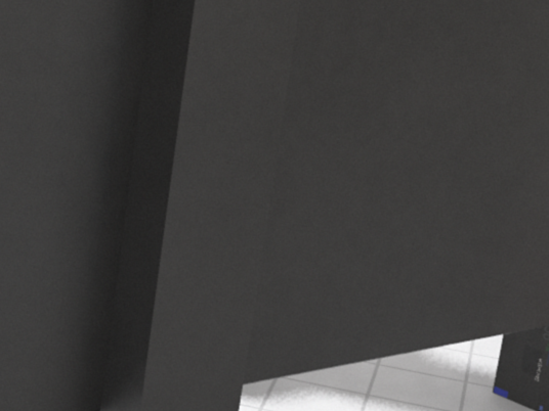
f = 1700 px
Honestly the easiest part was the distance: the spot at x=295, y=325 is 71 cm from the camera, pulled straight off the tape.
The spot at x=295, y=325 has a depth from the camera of 71 cm.
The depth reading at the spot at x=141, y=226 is 62 cm.
